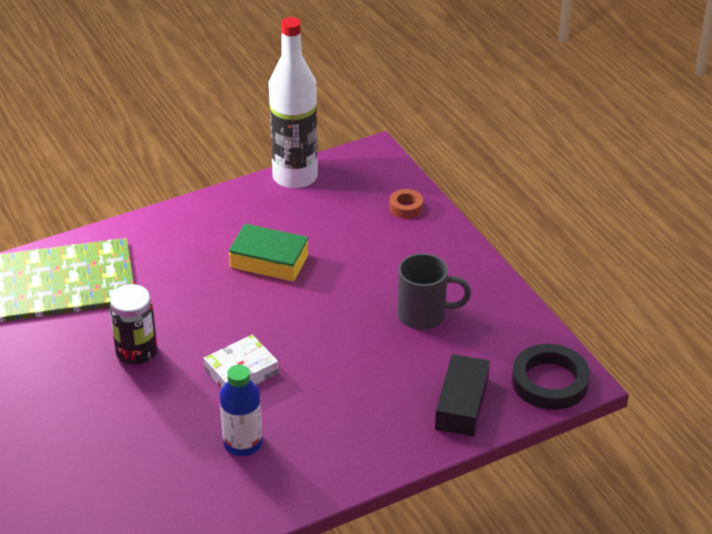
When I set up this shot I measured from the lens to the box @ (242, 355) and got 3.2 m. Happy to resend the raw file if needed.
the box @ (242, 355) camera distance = 3.2 m
